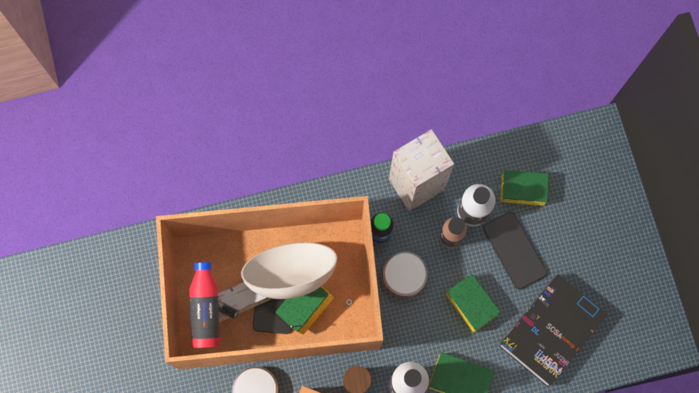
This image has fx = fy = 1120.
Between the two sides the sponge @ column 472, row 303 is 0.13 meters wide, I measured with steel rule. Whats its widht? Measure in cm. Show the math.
Real size = 13.0 cm (from the question)
There's nothing to calculate: the width is 13.0 cm.
